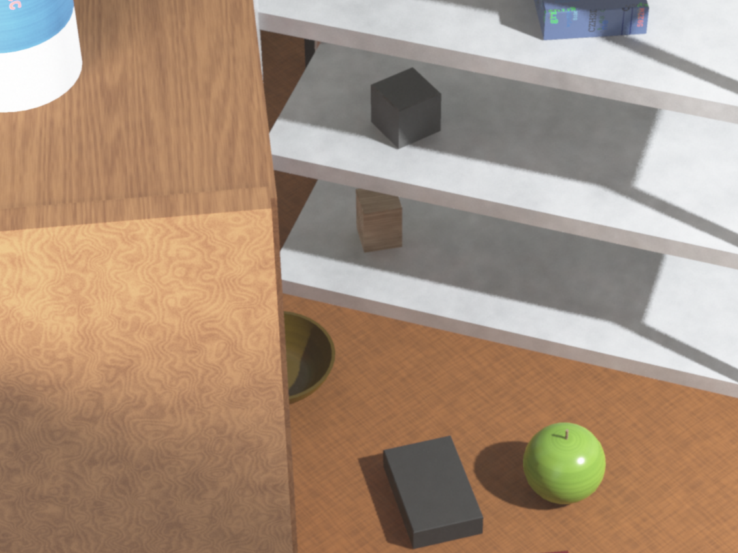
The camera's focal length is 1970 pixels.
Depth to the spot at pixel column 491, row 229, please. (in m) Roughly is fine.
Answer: Approximately 1.85 metres
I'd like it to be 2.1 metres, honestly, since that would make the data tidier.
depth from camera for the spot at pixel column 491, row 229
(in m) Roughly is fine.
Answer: Approximately 1.85 metres
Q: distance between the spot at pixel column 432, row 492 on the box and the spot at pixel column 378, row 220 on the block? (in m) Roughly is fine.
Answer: Approximately 0.3 metres
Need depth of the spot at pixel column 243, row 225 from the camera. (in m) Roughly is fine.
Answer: Approximately 1.03 metres
